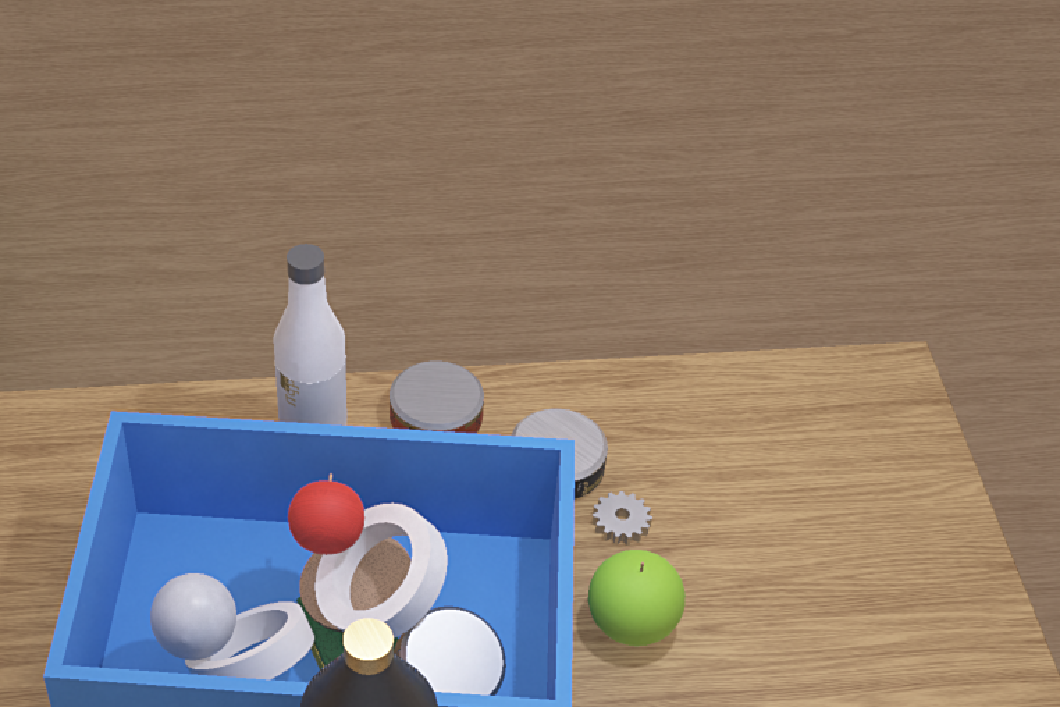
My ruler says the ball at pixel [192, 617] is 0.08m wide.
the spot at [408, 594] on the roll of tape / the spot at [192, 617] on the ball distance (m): 0.2
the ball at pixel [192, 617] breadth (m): 0.08
